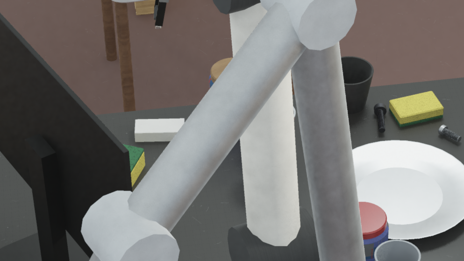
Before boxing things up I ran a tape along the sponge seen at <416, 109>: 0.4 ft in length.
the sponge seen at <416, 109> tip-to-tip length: 0.4 ft
